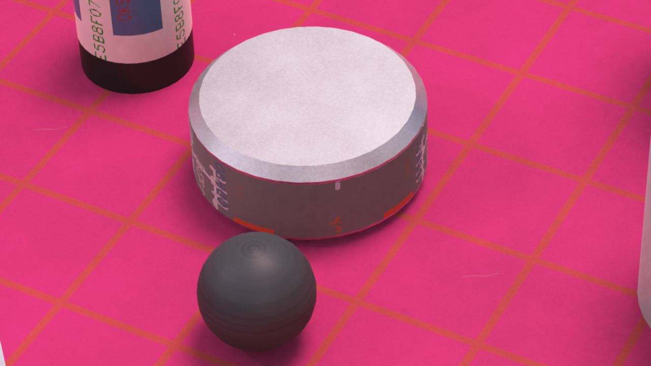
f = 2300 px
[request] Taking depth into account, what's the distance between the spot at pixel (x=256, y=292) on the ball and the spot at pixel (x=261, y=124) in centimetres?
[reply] 8.2 cm
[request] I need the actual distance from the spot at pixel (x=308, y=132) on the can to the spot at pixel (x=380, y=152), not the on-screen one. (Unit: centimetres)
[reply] 2.6 cm
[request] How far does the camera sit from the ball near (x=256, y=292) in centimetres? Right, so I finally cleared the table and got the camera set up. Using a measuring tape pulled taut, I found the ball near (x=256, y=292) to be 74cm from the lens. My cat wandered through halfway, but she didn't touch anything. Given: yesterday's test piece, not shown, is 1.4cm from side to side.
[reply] 74 cm
